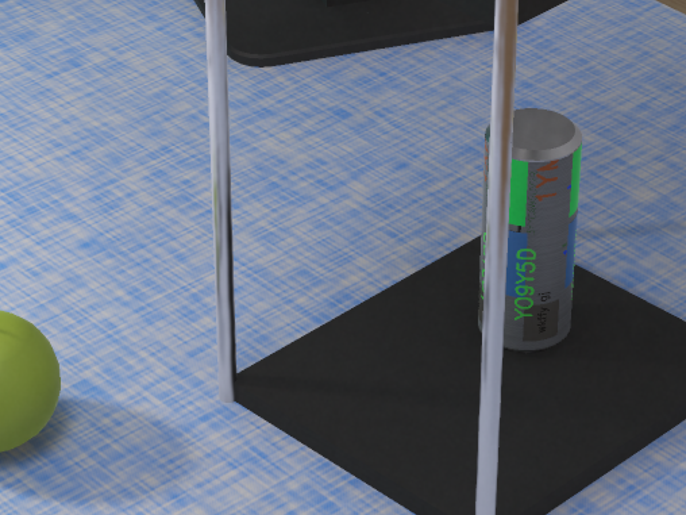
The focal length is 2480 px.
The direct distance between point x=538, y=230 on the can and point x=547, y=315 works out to 6 cm.
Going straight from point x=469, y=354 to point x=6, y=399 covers 27 cm.
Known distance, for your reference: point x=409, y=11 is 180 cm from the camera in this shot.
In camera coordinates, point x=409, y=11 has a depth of 180 cm.
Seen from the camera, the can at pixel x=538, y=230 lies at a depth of 139 cm.
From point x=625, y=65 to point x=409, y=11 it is 16 cm.
